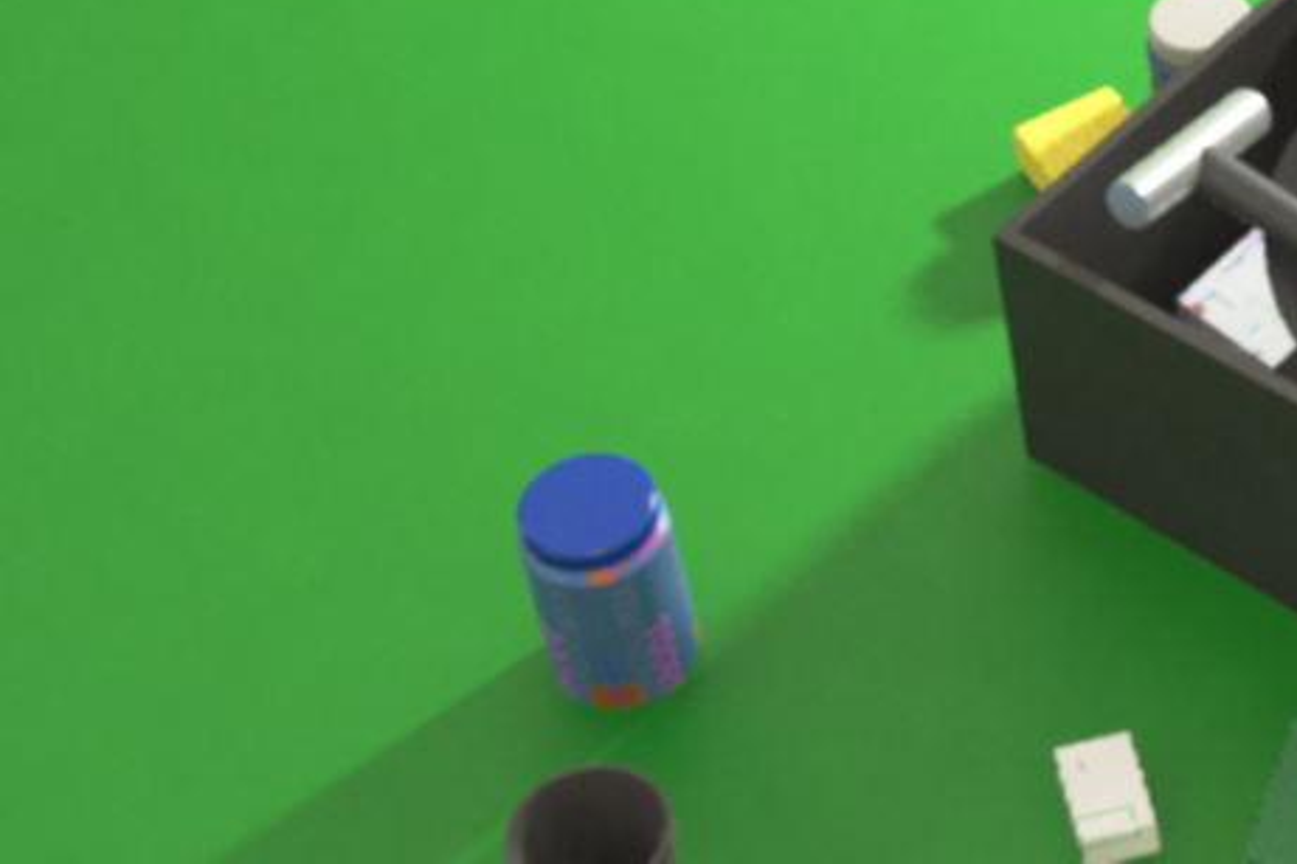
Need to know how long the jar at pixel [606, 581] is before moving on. It's about 13 cm long.
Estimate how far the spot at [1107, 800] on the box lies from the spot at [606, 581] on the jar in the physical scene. Around 28 cm.
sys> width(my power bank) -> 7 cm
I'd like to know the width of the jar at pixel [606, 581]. Approximately 7 cm.
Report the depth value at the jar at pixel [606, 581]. That's 217 cm.
